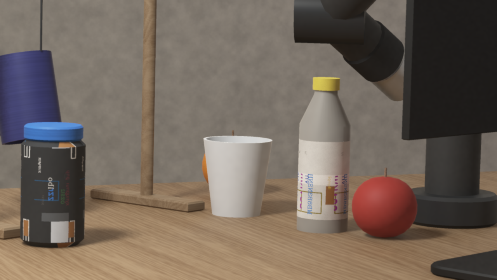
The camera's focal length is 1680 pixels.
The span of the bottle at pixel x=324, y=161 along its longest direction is 17 centimetres.
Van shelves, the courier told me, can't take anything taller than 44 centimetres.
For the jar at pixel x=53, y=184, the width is 7 centimetres.
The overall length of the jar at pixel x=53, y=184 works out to 13 centimetres.
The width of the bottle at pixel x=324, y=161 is 6 centimetres.
